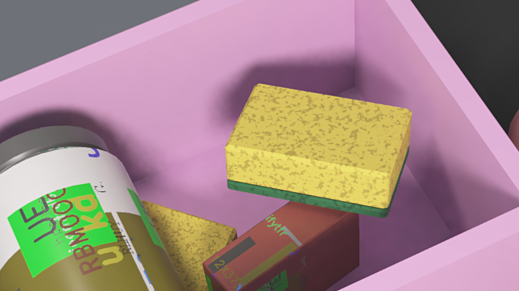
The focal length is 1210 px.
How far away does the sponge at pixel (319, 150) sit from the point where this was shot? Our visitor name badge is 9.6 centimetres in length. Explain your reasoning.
True size ≈ 9.1 cm
Edges: (231, 132), (404, 165)
Size in pixels = √((404 − 231)² + (165 − 132)²) = 176 px
Depth = focal length × true size / size in pixels = 1210 × 9.1 / 176 = 62.6 cm
